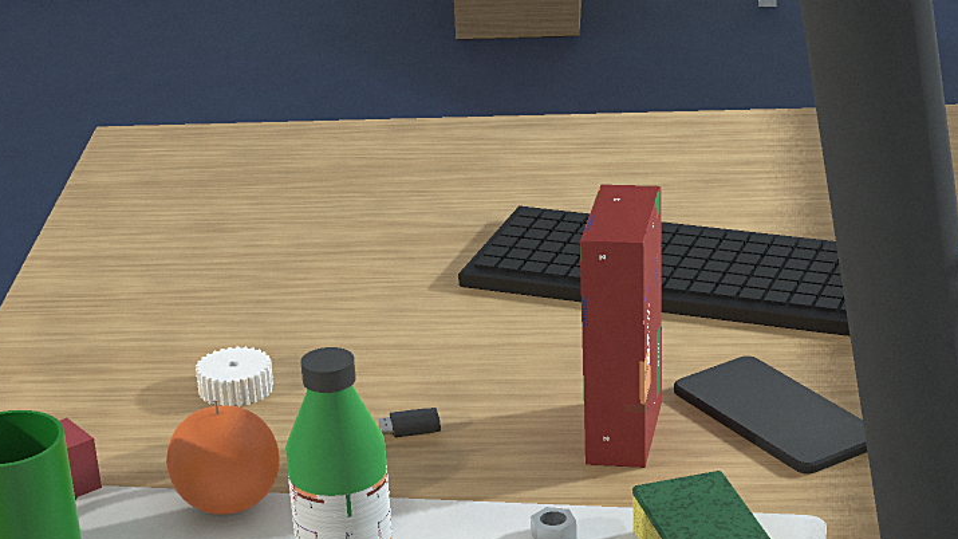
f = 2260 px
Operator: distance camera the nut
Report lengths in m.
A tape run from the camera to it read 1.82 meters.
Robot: 1.82 meters.
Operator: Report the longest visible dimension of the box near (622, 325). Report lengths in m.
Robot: 0.24 meters.
